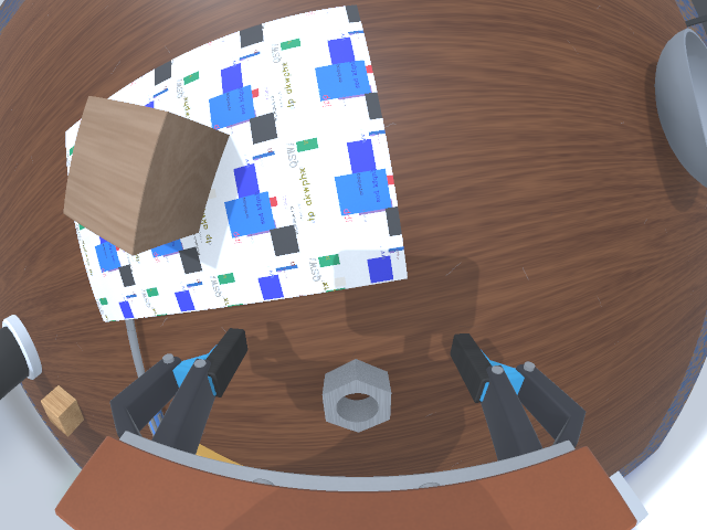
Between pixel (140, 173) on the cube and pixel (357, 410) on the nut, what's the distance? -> They're about 167 mm apart.
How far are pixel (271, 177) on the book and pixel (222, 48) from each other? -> It comes to 74 mm.
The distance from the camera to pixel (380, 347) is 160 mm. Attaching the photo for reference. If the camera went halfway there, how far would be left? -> That comes to 80 mm.
